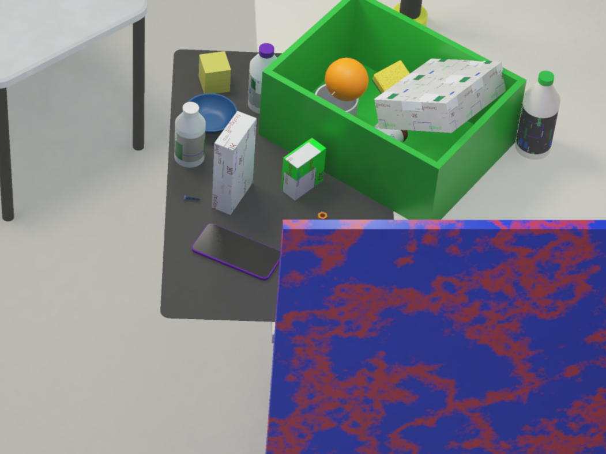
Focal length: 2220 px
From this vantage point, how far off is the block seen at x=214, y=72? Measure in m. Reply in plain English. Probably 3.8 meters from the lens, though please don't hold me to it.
The block seen at x=214, y=72 sits about 4.33 meters away.

